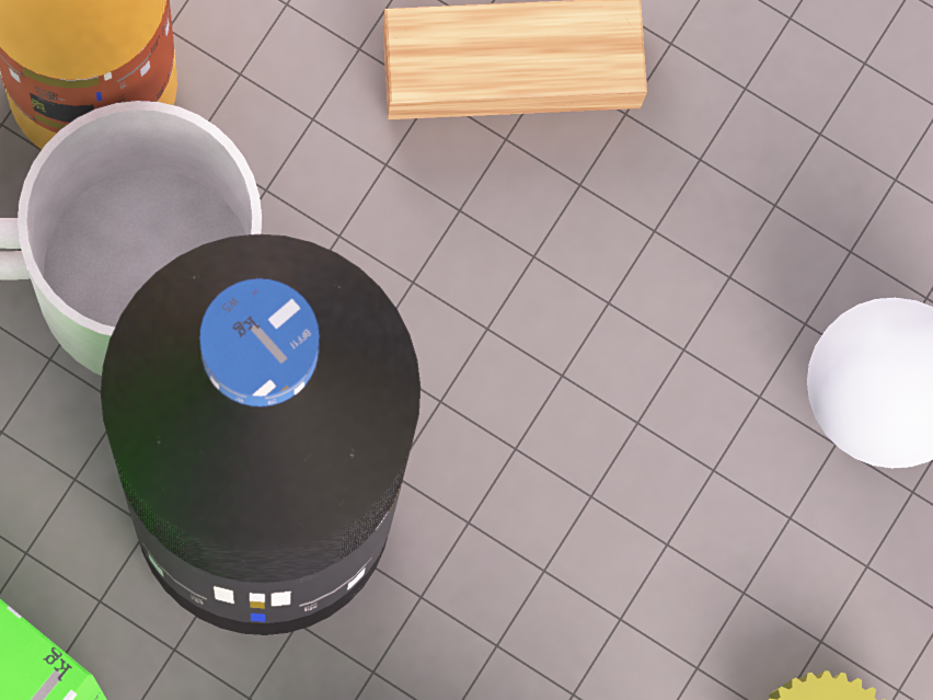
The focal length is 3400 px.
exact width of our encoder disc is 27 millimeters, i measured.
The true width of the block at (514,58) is 38 millimeters.
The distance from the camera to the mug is 1178 millimeters.
